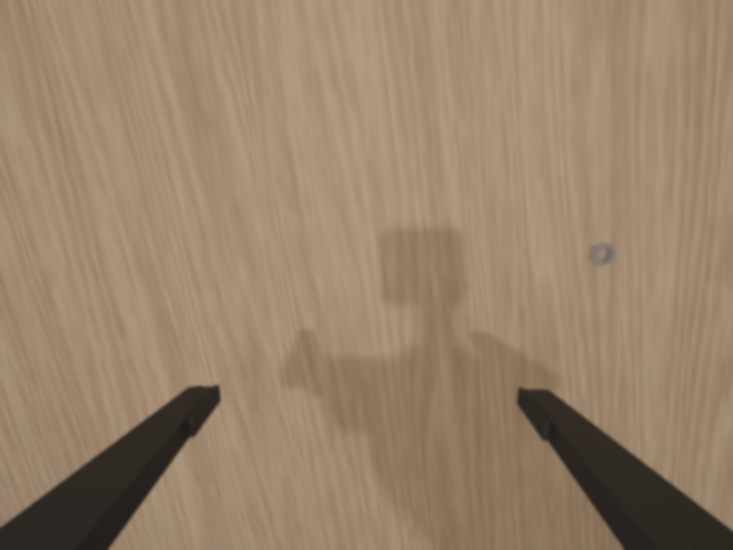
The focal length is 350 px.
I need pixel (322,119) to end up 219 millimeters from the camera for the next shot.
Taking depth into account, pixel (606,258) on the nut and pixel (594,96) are 74 millimeters apart.
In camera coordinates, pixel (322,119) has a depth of 165 millimeters.
